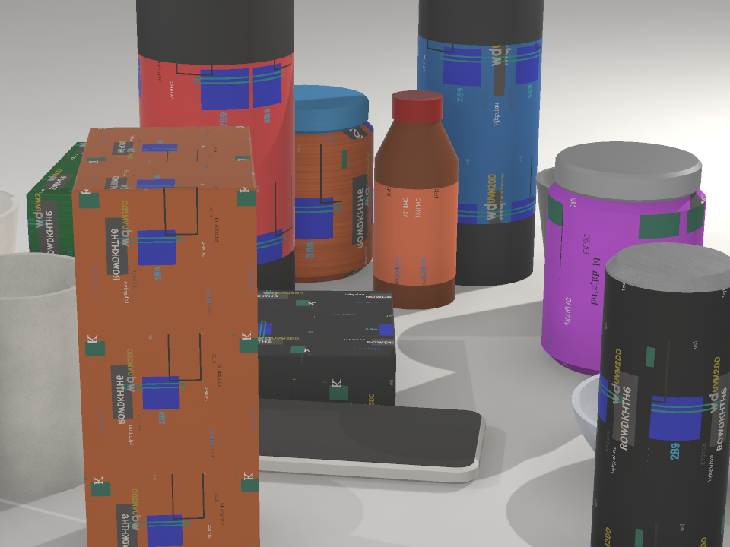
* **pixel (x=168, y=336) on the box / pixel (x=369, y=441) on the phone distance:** 21.3 centimeters.
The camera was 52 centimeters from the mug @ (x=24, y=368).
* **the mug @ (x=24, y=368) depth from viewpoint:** 52 centimeters.
